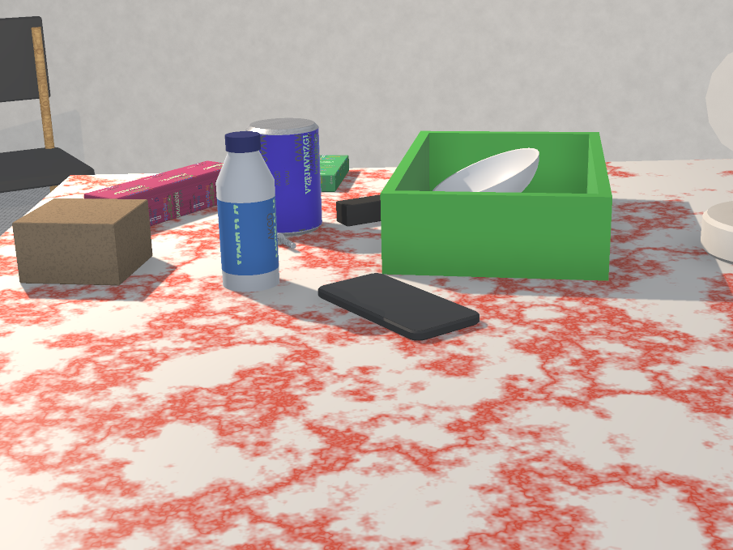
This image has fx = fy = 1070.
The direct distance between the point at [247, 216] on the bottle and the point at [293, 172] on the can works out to 0.17 meters.
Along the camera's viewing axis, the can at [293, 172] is 1.07 meters out.
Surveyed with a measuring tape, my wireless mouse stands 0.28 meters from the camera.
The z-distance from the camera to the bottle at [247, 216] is 0.91 meters.
